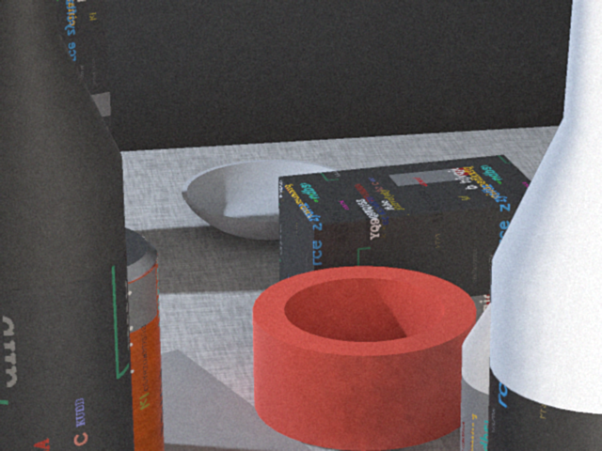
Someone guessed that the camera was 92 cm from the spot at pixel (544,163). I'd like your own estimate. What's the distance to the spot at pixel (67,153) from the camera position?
80.9 cm
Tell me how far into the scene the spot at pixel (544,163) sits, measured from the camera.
72.4 cm
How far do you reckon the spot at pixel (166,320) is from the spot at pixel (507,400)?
44.7 cm
